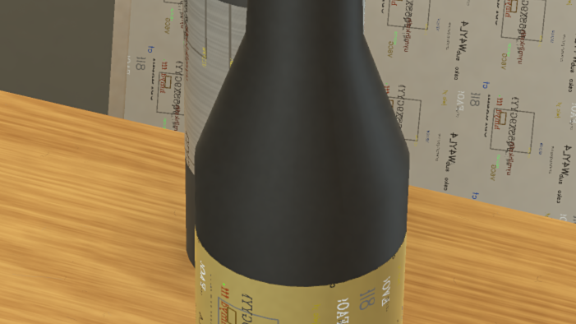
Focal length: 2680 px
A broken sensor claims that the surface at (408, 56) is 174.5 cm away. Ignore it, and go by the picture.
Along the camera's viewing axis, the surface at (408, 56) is 141.3 cm out.
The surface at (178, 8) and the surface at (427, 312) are 54.1 cm apart.
